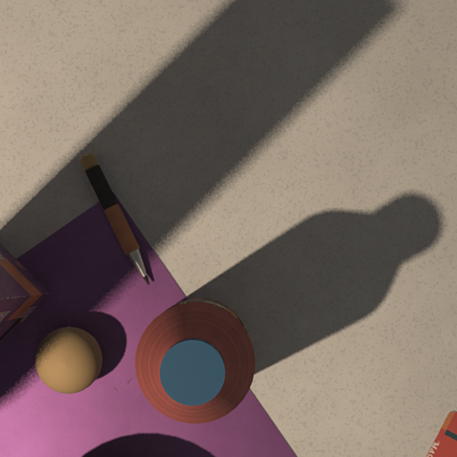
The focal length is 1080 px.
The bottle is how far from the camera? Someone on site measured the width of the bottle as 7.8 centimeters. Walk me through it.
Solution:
Physical size ≈ 7.8 cm (as stated)
Edge pixels: (140, 389), (248, 335)
Size in pixels = √((248 − 140)² + (389 − 335)²) = 121 px
Distance from the camera = focal length × physical size ÷ size in pixels = 1080 × 7.8 ÷ 121 = 69.6 cm
